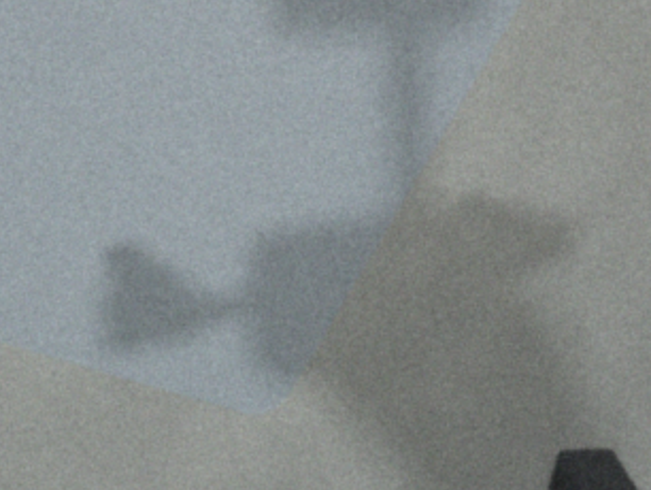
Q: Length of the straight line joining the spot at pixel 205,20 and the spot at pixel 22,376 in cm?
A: Looks like 13.5 centimeters.
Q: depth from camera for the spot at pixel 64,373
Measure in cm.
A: The depth is 24.6 centimeters.
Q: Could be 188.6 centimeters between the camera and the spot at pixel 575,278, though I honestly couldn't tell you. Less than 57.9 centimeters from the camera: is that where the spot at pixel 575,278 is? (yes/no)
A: yes
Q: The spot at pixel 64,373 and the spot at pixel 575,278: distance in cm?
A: Roughly 25 centimeters in a straight line.
